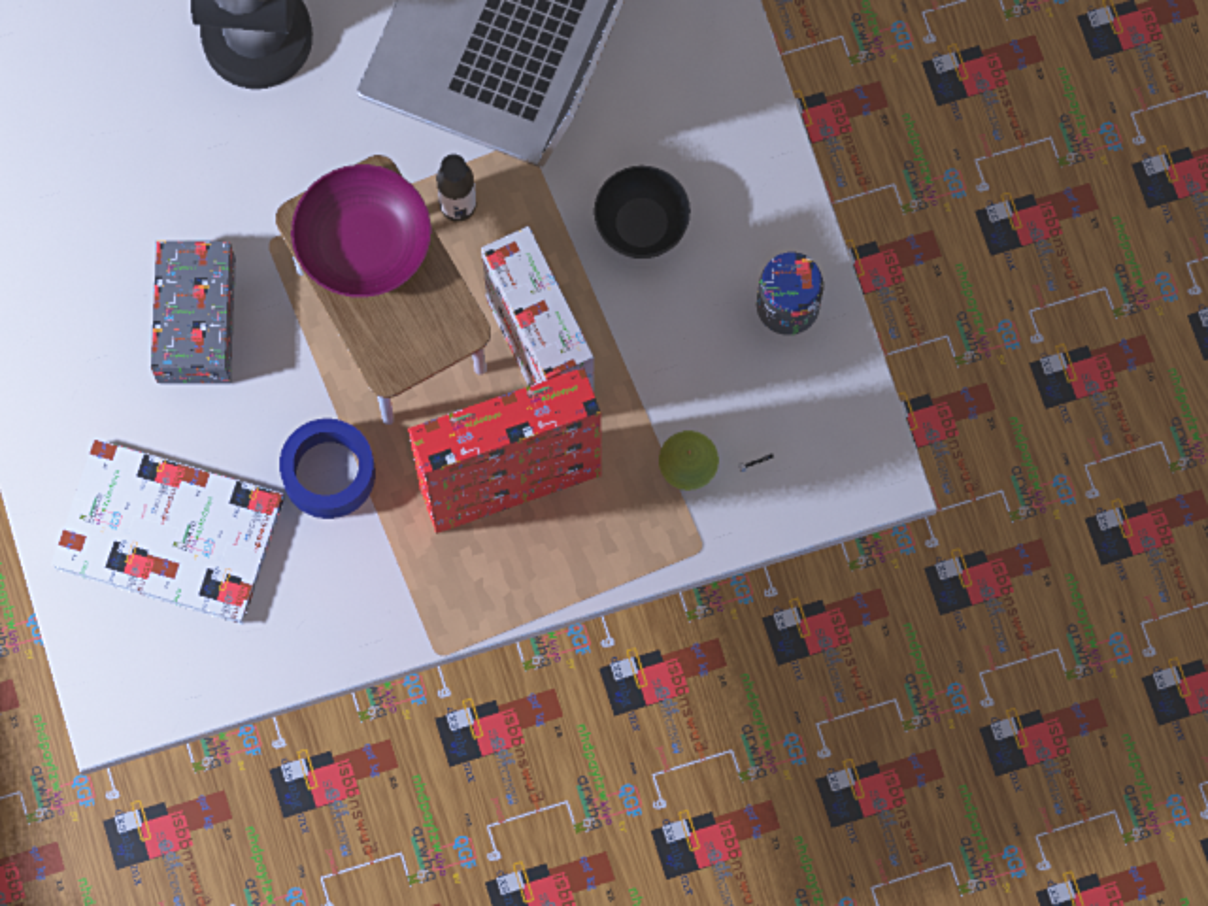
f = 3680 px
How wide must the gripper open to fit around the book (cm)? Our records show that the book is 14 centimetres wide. 14 centimetres
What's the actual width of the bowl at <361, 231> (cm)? 14 centimetres
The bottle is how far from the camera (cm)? 381 centimetres
